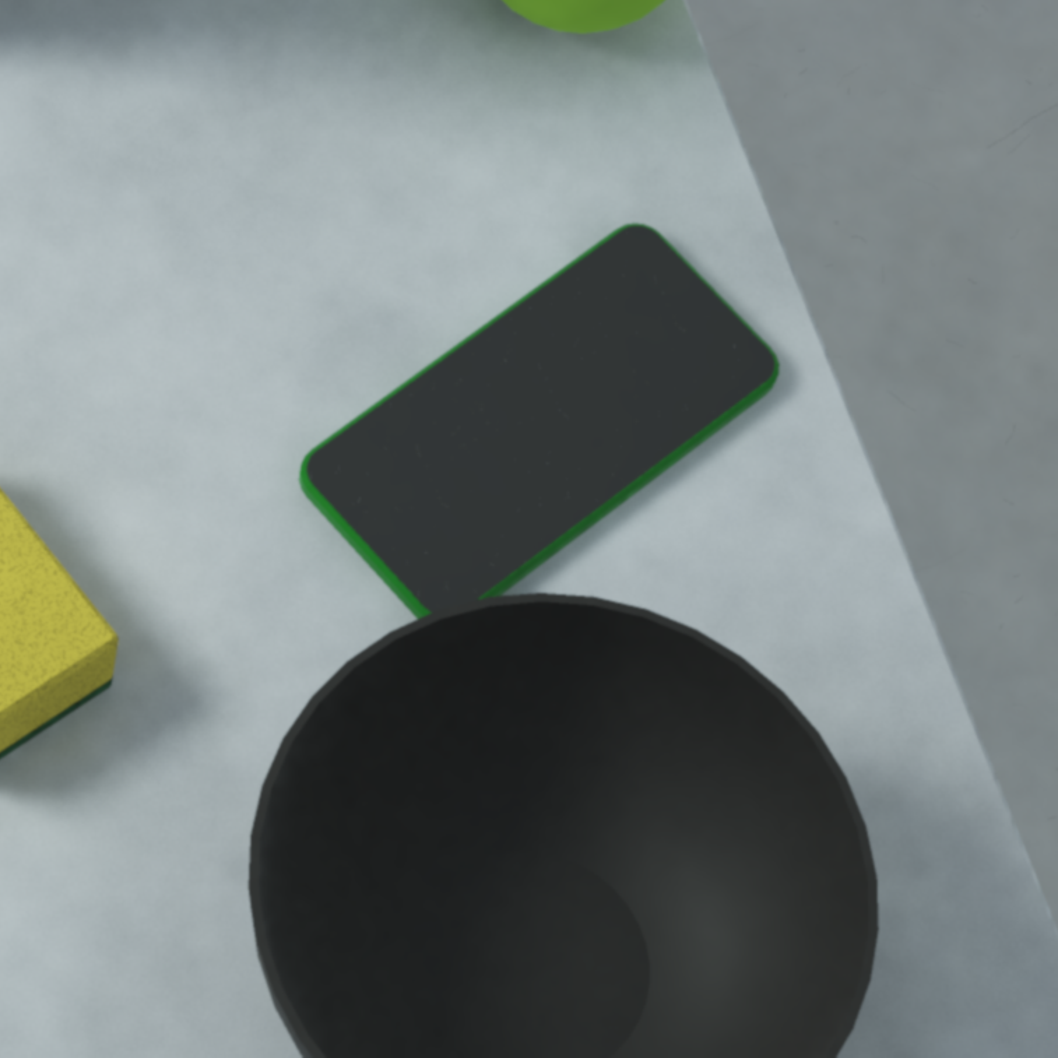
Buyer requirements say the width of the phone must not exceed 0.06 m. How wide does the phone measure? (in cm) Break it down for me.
Distance ≈ 139.4 cm
Edges: (472, 333), (607, 513)
Span in the image = √((607 - 472)² + (513 - 333)²) = 225 px
Focal length ≈ 4230 px
Actual span = distance · span in the image / focal length = 139.4 · 225 / 4230 = 7.4 cm
